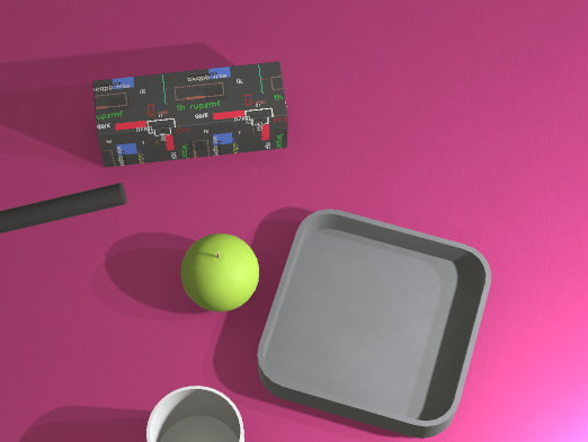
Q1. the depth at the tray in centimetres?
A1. 137 cm

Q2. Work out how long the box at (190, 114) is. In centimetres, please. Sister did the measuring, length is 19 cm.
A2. 19 cm

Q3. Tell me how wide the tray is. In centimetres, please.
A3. 19 cm

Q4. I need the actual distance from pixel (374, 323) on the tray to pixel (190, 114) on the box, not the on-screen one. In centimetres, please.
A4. 28 cm

